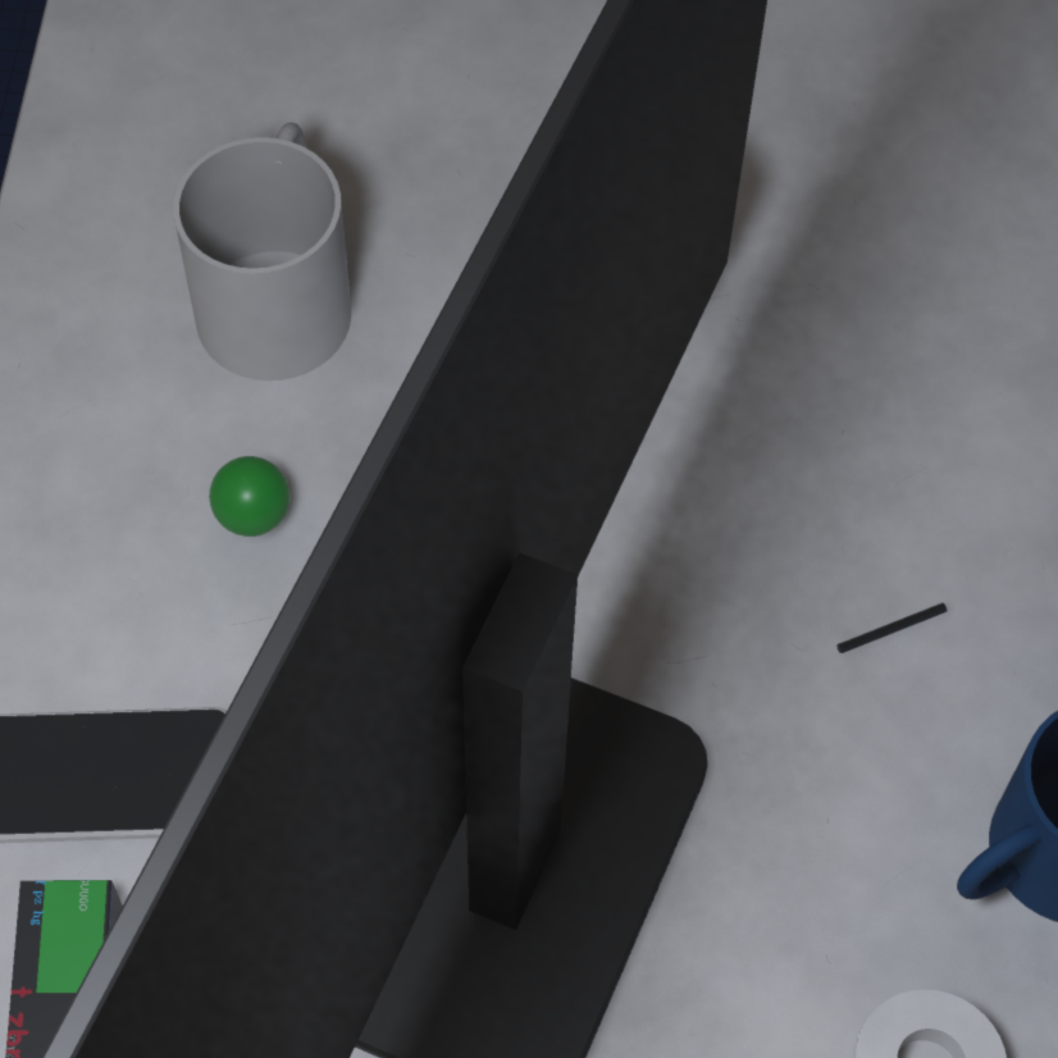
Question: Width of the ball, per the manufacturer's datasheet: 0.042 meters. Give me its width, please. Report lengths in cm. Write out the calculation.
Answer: Actual size ~ 4.2 cm, as given
No estimate is needed, so the answer is 4.2 cm.
